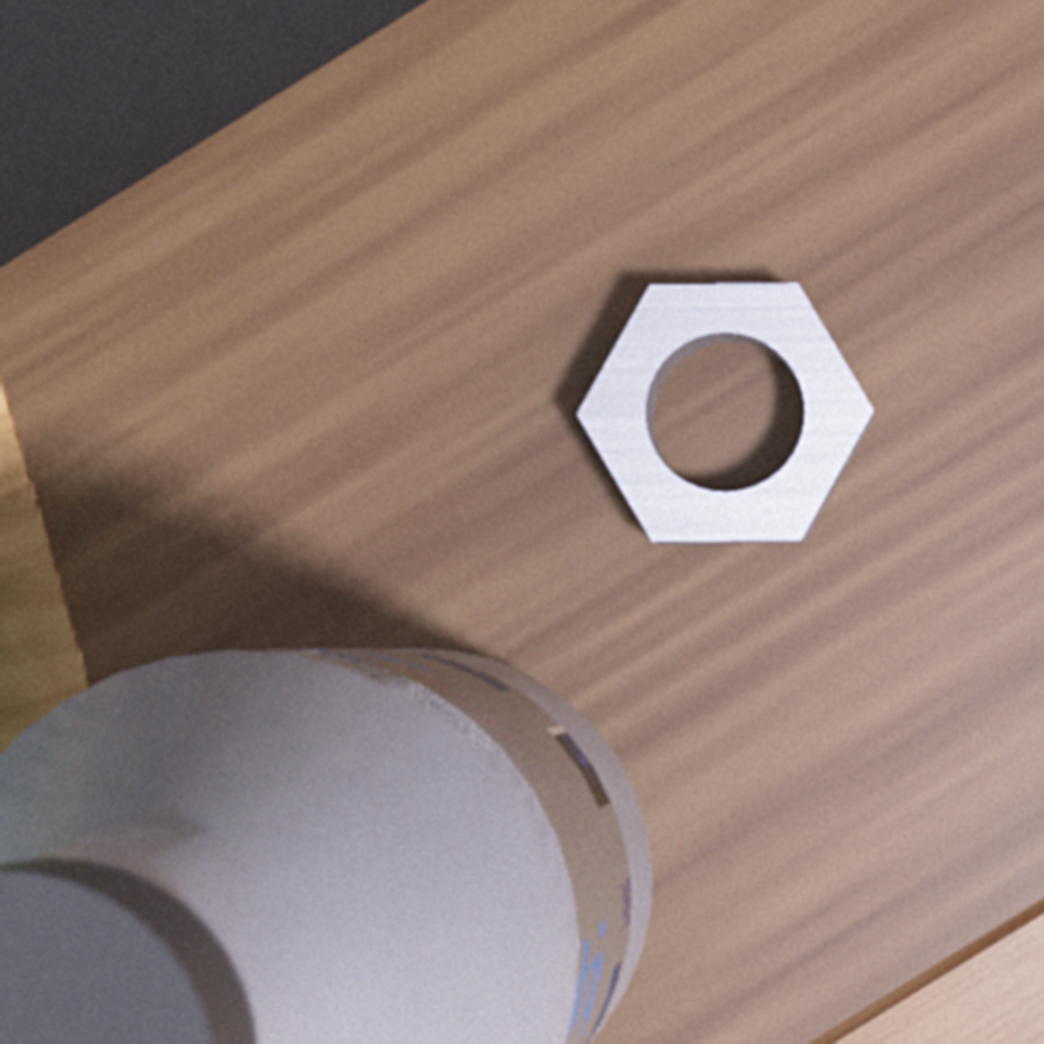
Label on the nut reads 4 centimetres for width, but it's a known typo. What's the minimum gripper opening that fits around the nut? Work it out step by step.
Distance ~ 48.1 cm
Endpoints: (618, 479), (836, 349)
Size in pixels = sqrt((836 - 618)**2 + (479 - 349)**2) = 254 px
Focal length ~ 3840 px
Actual size = distance * size in pixels / focal length = 48.1 * 254 / 3840 = 3.2 cm
